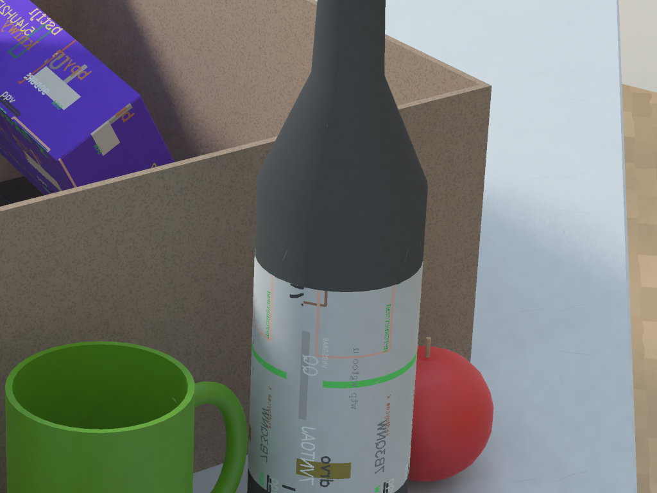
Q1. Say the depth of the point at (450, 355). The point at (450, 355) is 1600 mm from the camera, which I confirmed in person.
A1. In camera coordinates, the point at (450, 355) has a depth of 1600 mm.

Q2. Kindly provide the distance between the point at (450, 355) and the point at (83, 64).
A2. The vector from the point at (450, 355) to the point at (83, 64) has a length of 409 mm.

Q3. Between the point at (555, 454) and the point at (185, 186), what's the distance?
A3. The vector from the point at (555, 454) to the point at (185, 186) has a length of 340 mm.

